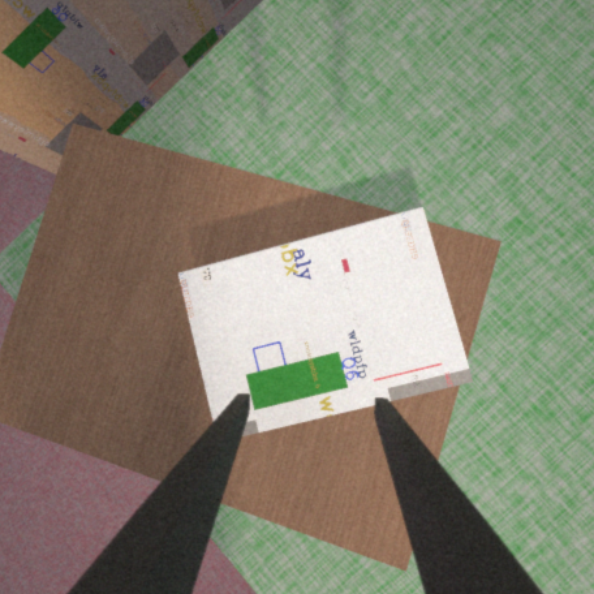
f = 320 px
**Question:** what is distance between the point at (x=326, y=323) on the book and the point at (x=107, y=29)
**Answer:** 21.8 inches.

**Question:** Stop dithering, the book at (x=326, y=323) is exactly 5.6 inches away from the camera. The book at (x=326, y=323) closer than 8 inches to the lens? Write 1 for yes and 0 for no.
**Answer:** 1

